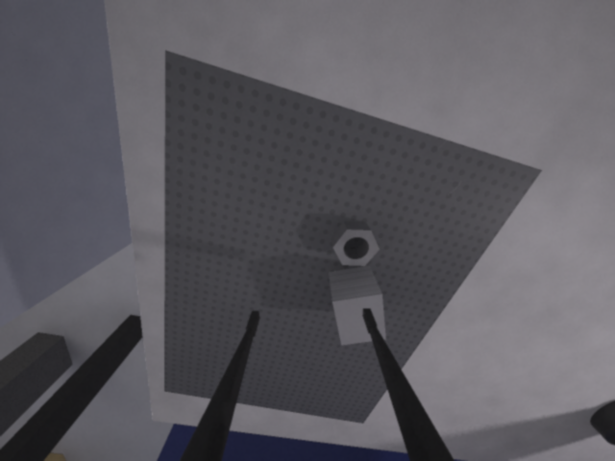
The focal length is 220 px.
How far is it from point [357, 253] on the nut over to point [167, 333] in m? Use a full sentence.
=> A straight line from point [357, 253] on the nut to point [167, 333] would be 0.222 meters long.
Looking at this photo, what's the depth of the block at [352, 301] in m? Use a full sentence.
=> The camera sees the block at [352, 301] at a depth of 0.169 meters.
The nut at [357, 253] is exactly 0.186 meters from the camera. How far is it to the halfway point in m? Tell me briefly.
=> That would be 0.093 meters.
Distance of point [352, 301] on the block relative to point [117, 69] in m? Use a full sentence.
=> Measured in 3D, the distance from point [352, 301] on the block to point [117, 69] is 0.223 meters.
